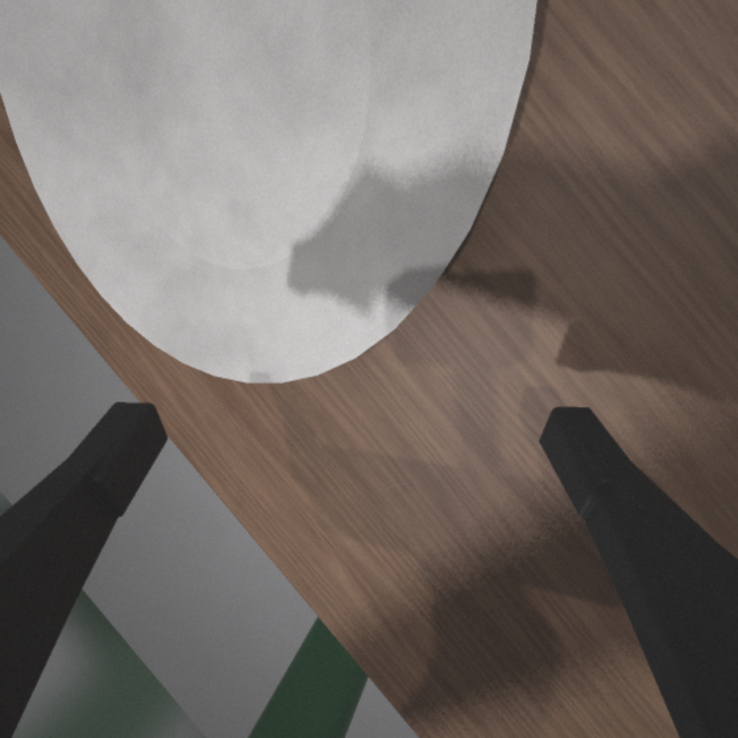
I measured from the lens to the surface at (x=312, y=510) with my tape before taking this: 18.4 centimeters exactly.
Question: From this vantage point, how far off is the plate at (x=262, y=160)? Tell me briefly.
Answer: That's 12.5 centimeters.

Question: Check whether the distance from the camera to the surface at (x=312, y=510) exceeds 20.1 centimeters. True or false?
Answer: false

